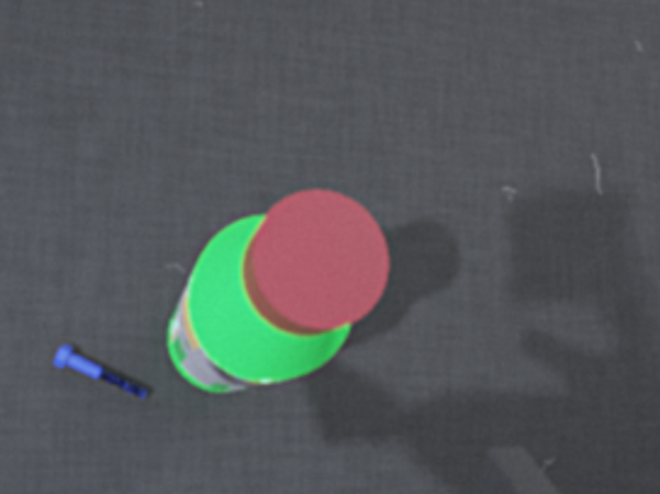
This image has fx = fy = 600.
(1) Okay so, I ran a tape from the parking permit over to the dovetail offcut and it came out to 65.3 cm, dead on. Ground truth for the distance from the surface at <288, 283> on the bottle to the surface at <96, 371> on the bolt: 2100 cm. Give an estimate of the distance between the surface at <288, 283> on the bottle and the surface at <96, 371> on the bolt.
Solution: About 13.4 cm, going by the photo. Is 2100 cm a typo?
